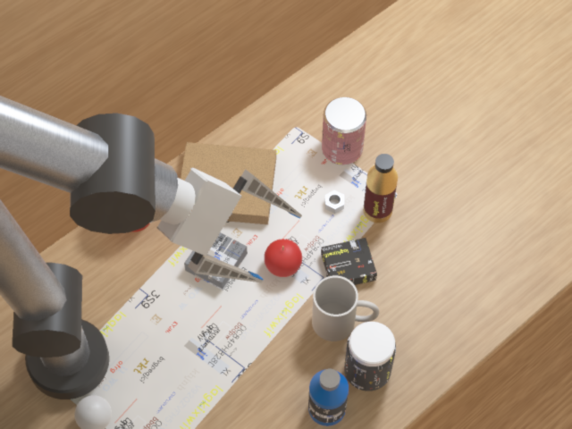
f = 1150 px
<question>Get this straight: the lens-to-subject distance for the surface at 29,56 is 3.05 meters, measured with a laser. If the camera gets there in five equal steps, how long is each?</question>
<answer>0.61 meters</answer>
